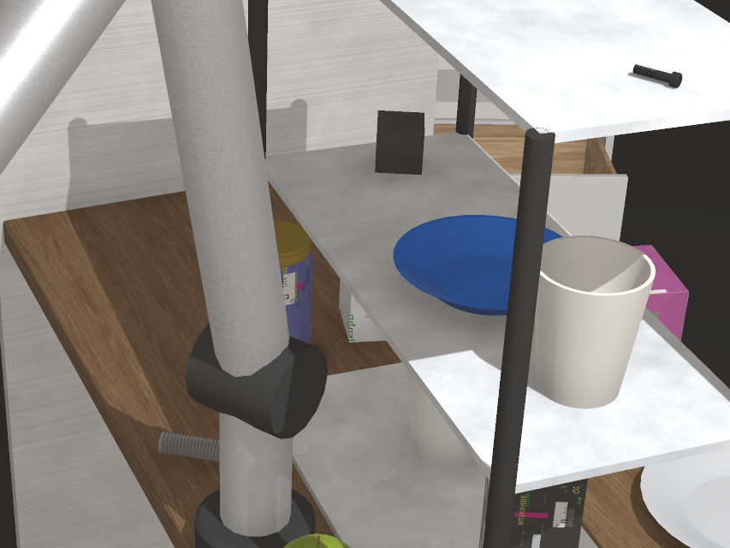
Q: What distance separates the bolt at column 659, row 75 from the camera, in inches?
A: Estimated at 37.7 inches.
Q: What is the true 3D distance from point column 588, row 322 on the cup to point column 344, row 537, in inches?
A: I get 15.4 inches.
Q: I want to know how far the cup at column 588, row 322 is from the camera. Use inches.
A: Depth: 41.3 inches.
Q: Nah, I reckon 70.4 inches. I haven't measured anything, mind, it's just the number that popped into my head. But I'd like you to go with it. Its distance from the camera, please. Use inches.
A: Looks like 41.3 inches.
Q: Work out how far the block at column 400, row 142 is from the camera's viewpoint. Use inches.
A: 54.5 inches.
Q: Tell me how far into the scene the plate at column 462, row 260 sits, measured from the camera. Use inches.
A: Maybe 49.6 inches.
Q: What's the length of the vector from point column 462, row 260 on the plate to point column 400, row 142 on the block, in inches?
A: Looks like 6.6 inches.
